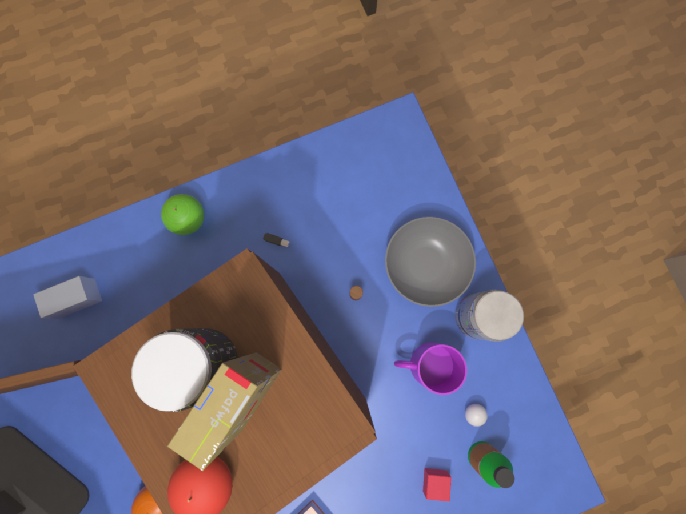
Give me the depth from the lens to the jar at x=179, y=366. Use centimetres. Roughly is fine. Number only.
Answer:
50
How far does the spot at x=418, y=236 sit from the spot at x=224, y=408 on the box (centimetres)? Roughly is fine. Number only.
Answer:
58
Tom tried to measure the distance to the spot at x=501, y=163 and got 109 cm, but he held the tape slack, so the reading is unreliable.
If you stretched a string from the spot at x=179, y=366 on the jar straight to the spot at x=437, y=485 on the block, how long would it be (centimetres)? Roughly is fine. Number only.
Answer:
56
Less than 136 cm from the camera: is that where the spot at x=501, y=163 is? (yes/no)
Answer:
no
